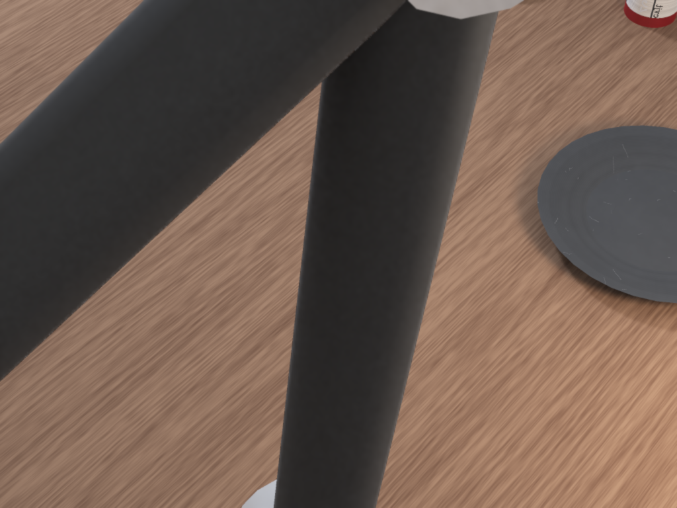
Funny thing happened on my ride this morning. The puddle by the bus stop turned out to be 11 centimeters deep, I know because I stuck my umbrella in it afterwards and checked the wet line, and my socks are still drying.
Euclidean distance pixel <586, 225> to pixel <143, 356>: 47 centimeters
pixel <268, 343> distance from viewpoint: 103 centimeters
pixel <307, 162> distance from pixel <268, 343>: 25 centimeters
